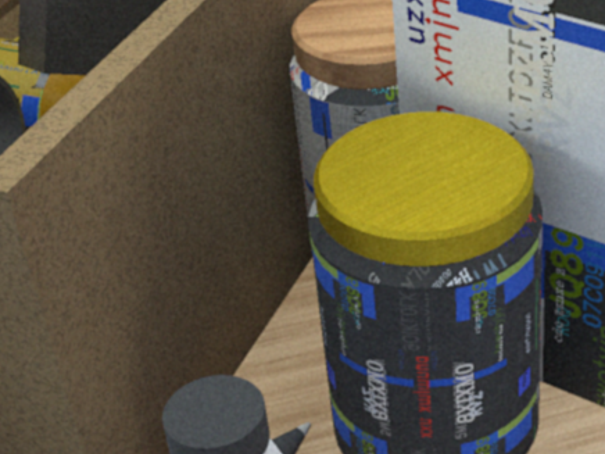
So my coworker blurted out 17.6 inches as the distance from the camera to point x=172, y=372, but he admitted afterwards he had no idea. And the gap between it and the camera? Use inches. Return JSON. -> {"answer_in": 20.8}
